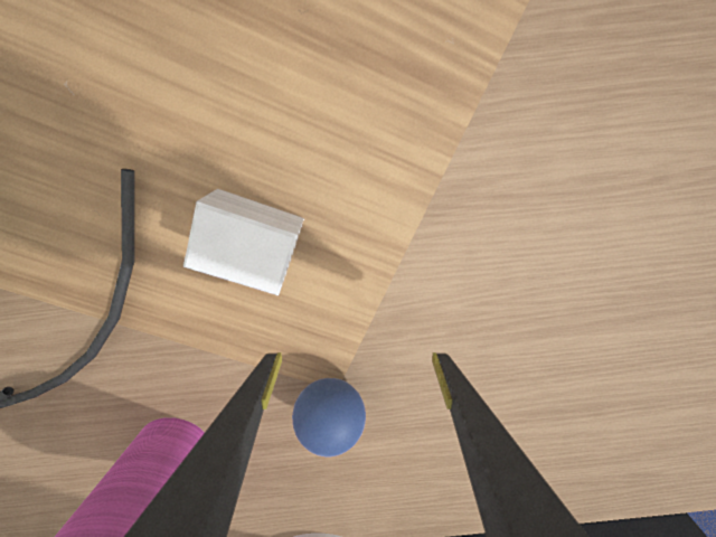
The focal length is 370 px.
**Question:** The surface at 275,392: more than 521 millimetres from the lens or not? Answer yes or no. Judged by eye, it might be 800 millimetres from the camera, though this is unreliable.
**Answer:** No.

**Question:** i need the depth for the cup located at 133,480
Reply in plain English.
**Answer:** The camera sees the cup located at 133,480 at a depth of 194 millimetres.

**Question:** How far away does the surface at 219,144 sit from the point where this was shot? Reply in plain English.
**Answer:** The surface at 219,144 is at a depth of 177 millimetres.

